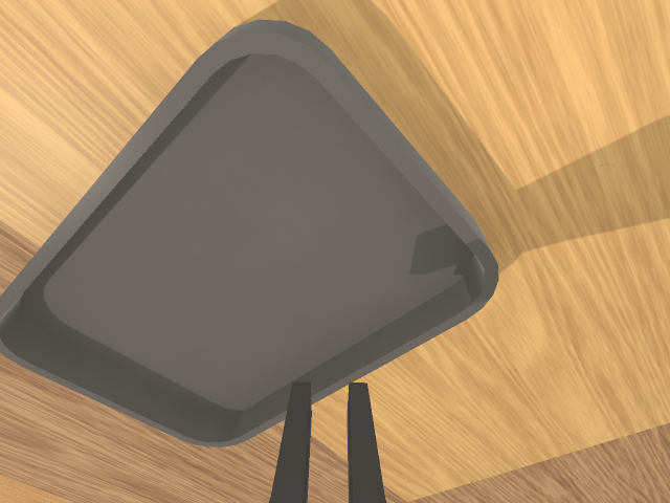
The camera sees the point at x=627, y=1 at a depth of 9 centimetres.
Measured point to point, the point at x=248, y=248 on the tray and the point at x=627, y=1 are 11 centimetres apart.
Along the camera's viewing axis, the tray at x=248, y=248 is 13 centimetres out.
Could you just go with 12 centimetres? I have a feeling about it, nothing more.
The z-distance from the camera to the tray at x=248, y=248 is 13 centimetres.
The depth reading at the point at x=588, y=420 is 19 centimetres.
